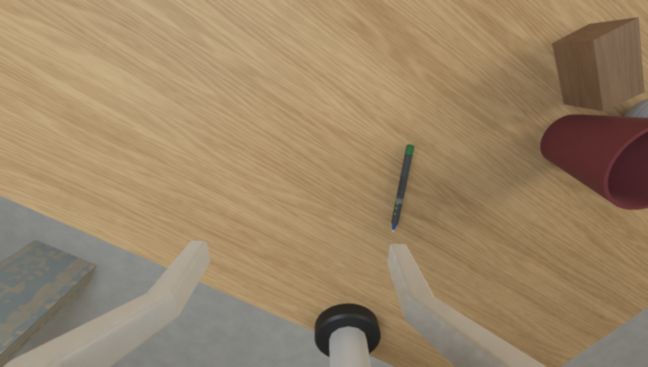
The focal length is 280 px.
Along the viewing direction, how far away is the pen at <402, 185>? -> 30.1 centimeters
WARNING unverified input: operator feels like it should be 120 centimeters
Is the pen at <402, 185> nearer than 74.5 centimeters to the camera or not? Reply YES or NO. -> YES
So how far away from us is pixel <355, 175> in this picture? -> 30.4 centimeters
